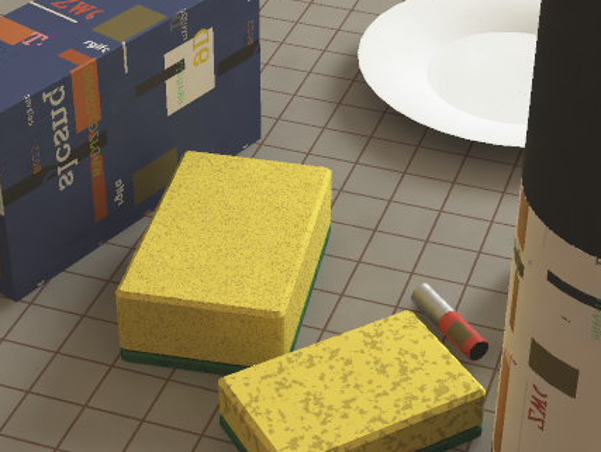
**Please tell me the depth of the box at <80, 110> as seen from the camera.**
63.7 cm

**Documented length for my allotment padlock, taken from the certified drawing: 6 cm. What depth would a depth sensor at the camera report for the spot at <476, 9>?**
84.9 cm

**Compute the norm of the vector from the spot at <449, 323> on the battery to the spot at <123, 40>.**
18.6 cm

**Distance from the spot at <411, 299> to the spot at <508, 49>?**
23 cm

